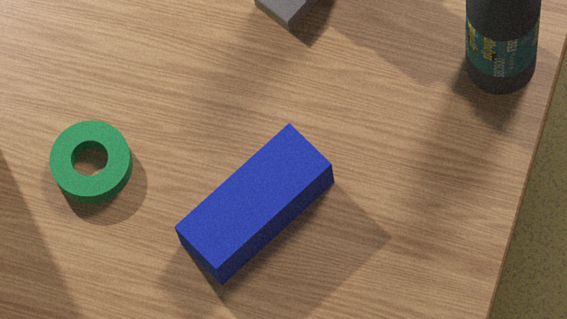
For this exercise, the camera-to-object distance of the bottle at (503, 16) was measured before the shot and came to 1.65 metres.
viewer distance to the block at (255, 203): 1.72 metres
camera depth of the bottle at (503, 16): 1.65 metres
